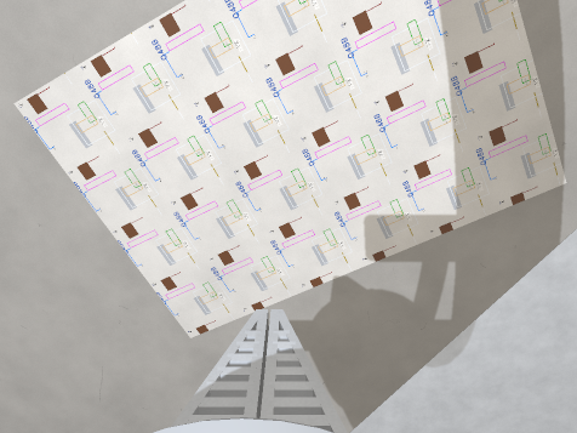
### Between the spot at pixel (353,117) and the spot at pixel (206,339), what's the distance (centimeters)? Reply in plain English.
My estimate is 20.9 cm.

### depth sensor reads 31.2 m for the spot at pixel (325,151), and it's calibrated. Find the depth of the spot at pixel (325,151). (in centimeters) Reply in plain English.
31.2 m can't be right. It looks like about 31.2 cm.

